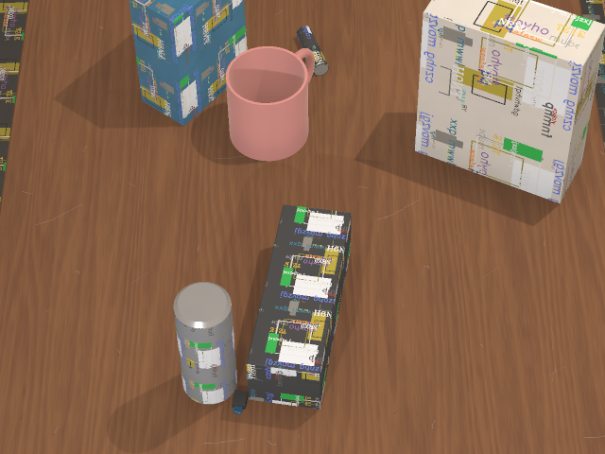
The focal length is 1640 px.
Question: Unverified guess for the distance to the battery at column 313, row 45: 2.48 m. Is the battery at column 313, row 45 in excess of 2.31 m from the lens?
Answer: no

